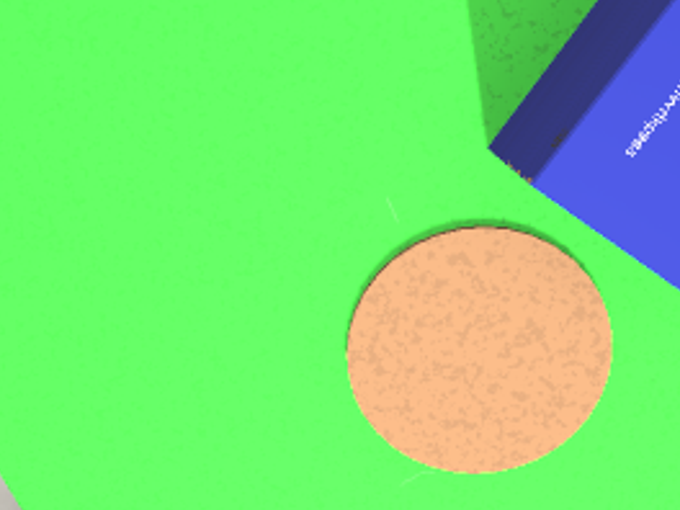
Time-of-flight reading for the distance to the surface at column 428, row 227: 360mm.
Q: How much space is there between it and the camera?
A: 360mm
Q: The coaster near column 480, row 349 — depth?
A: About 370mm
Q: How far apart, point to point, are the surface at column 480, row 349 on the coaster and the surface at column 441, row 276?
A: About 37mm
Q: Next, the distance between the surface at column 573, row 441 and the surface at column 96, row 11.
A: About 279mm
